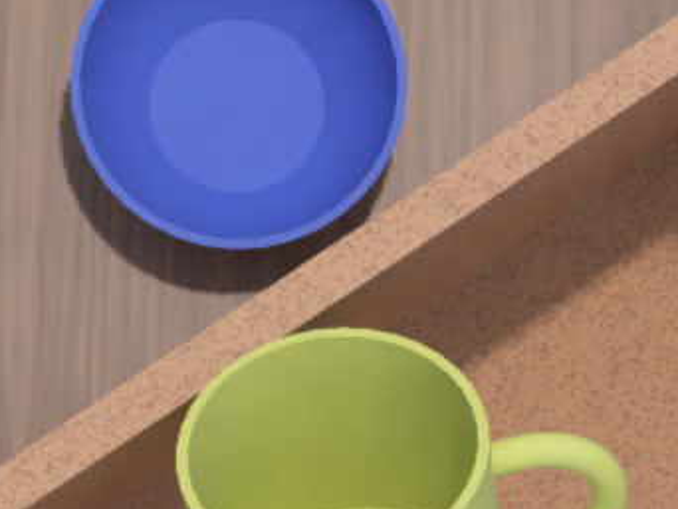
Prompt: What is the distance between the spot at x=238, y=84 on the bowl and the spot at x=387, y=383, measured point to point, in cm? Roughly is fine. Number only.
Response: 20

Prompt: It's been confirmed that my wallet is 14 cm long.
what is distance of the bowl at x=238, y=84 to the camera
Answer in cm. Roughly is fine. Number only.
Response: 132

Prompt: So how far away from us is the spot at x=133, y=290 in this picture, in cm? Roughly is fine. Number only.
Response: 131

